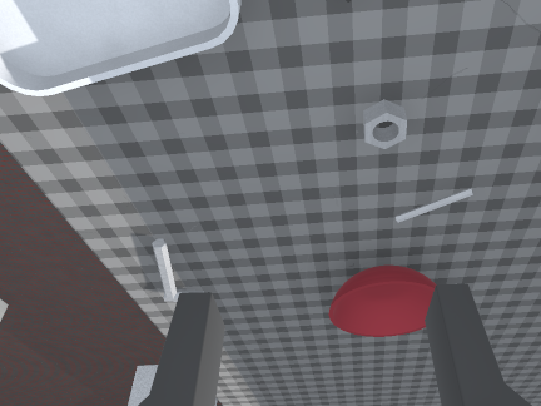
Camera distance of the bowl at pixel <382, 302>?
It's roughly 33.4 cm from the lens.
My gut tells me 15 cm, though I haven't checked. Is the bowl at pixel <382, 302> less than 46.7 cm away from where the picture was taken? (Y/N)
Y
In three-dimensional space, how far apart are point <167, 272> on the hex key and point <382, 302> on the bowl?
I get 16.1 cm.
